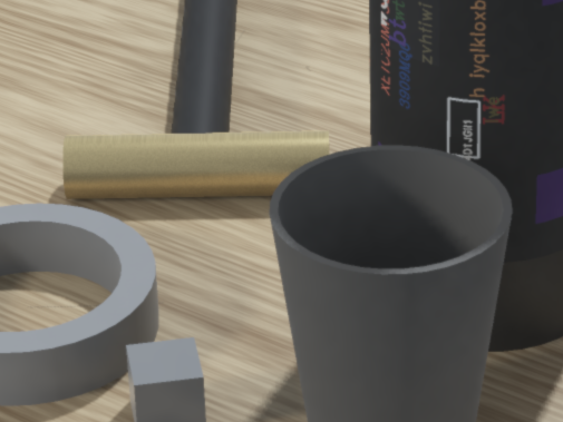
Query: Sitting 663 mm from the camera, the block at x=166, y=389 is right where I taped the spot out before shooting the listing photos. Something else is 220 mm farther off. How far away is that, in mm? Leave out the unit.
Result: 883
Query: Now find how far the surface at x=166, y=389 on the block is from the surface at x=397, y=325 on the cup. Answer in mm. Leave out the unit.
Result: 84
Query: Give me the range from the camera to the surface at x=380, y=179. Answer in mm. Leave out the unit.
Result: 656
